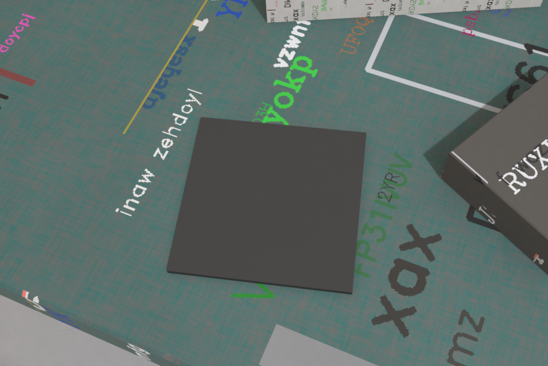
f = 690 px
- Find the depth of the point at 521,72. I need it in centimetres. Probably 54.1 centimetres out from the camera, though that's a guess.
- Maybe 40.8 centimetres.
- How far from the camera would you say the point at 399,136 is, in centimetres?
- 39 centimetres, roughly.
